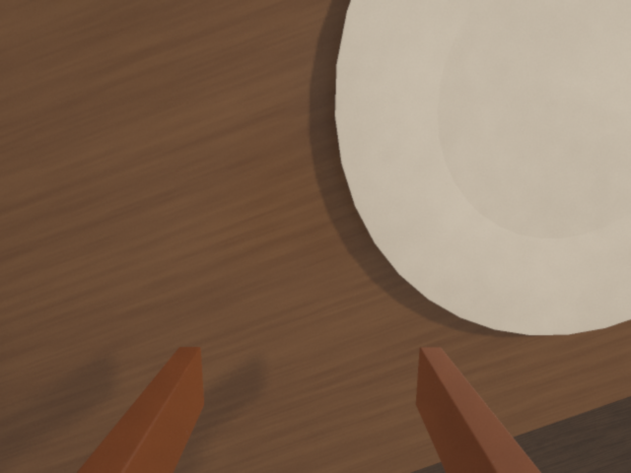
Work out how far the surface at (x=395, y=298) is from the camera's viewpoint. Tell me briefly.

19.9 centimetres from the camera.

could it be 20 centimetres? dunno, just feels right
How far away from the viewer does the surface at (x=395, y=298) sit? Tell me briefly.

Approximately 19.9 centimetres.

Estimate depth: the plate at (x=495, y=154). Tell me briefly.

Close to 17.9 centimetres.

